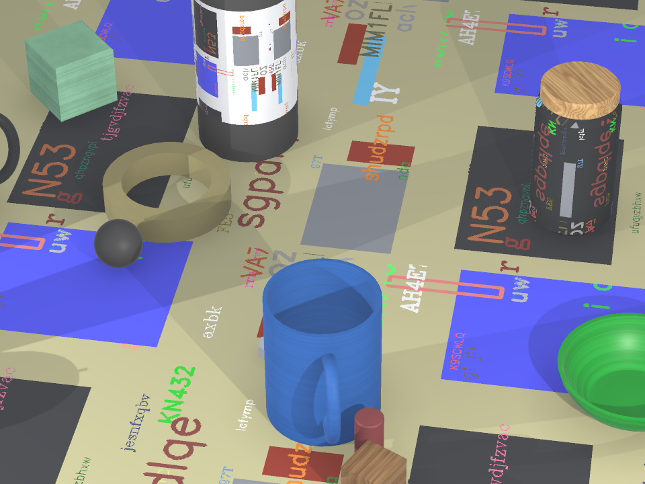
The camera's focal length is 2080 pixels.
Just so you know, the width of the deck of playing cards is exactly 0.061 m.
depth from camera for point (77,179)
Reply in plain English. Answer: Maybe 1.79 m.
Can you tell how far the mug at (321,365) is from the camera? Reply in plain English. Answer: The depth is 1.48 m.
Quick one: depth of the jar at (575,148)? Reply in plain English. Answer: Looks like 1.66 m.
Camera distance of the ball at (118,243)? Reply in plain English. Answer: Estimated at 1.67 m.
